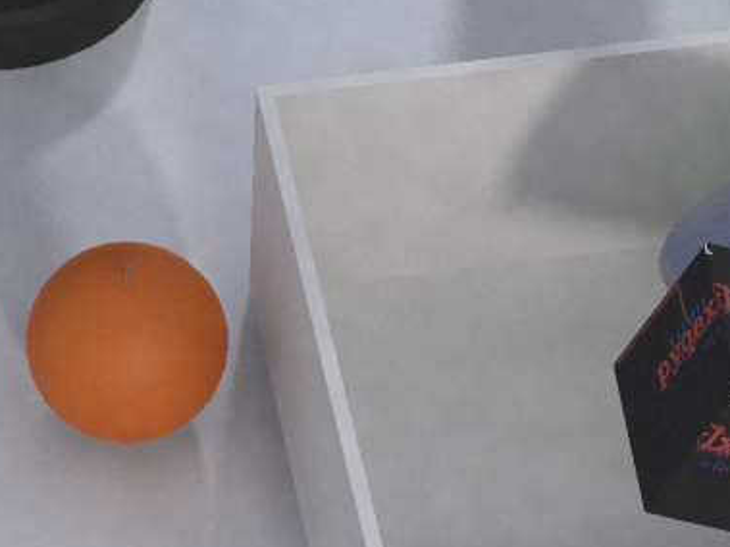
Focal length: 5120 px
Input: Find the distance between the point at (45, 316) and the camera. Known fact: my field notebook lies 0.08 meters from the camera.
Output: ~1.95 meters
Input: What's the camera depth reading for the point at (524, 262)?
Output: ~2.05 meters
